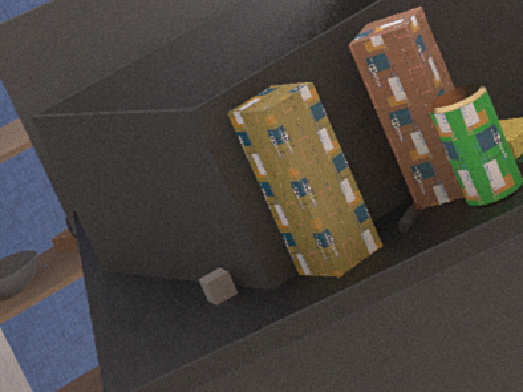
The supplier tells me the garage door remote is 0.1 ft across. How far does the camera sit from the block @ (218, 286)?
6.4 ft.

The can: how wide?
0.2 ft.

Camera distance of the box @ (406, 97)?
6.4 ft.

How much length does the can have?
0.4 ft.

